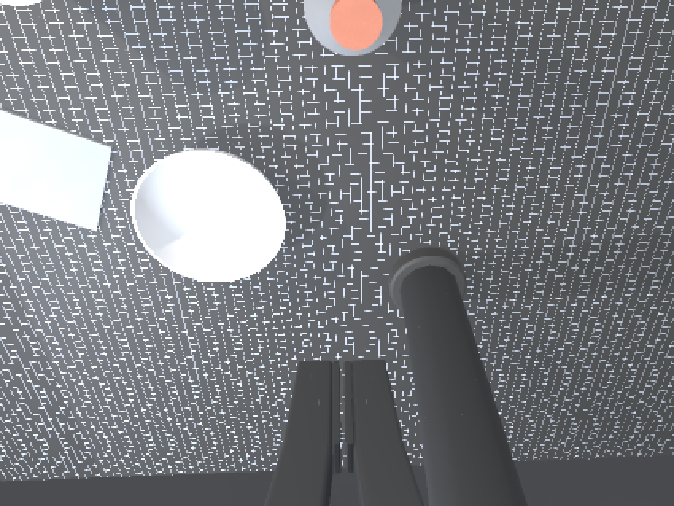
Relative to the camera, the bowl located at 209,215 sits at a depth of 23 inches.
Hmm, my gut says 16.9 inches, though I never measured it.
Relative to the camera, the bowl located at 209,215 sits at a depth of 23 inches.
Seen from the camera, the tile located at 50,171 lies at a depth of 21.7 inches.
